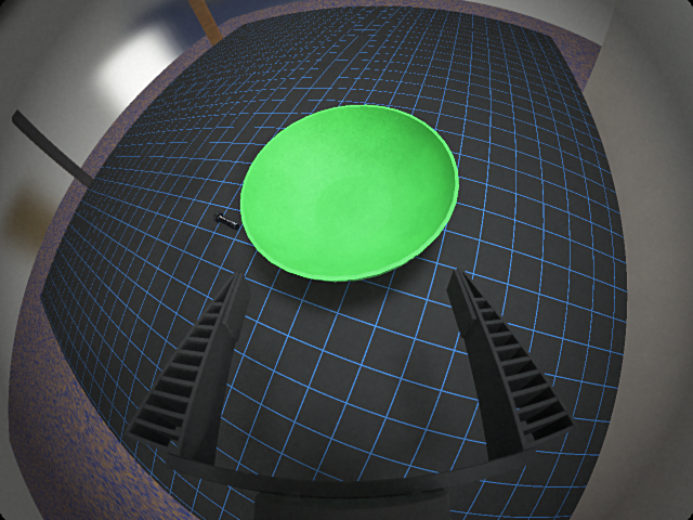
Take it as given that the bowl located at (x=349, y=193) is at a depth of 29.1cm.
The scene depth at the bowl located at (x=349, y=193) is 29.1cm.
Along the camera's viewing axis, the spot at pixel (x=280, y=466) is 19.7cm out.
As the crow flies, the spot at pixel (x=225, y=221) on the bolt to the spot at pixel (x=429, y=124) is 29.6cm.
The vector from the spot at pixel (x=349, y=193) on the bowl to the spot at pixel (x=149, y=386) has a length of 34.6cm.
